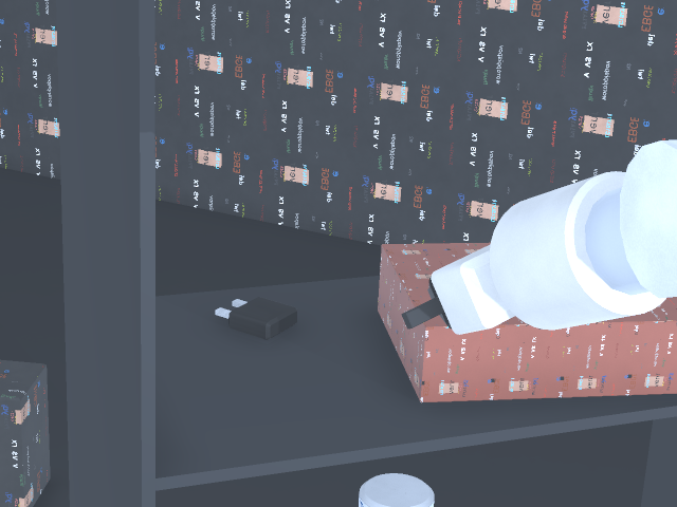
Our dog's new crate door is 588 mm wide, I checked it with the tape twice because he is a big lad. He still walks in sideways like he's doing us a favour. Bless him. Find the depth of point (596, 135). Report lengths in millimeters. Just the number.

3553

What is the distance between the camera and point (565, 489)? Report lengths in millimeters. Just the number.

2701

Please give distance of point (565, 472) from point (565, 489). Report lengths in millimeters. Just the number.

67

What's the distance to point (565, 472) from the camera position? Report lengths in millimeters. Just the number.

2763

